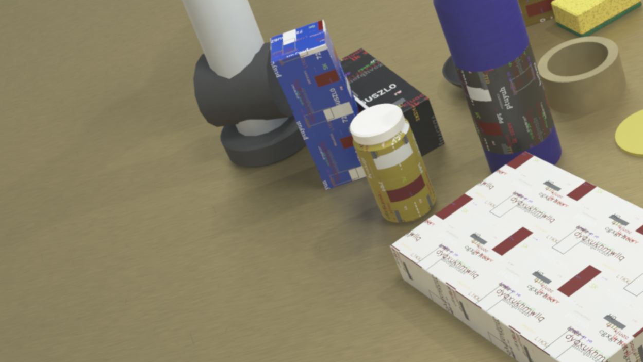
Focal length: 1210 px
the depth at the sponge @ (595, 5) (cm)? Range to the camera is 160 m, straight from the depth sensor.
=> I think there's been a mix-up: it looks like 160 centimeters, not 160 m.
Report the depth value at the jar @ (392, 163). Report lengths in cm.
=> 137 centimeters
